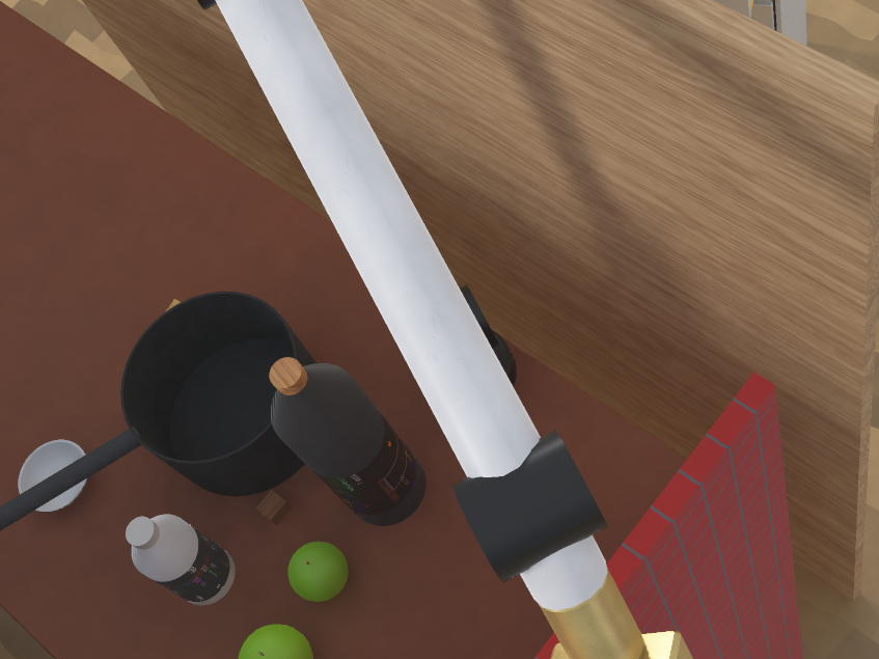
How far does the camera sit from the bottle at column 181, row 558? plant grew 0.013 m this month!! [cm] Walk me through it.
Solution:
Actual size ≈ 6.3 cm
Endpoints: (161, 583), (196, 530)
Apparent size = √((196 − 161)² + (583 − 530)²) = 64 px
Focal length ≈ 1370 px
Distance = focal length × actual size / apparent size = 1370 × 6.3 / 64 = 134.9 cm
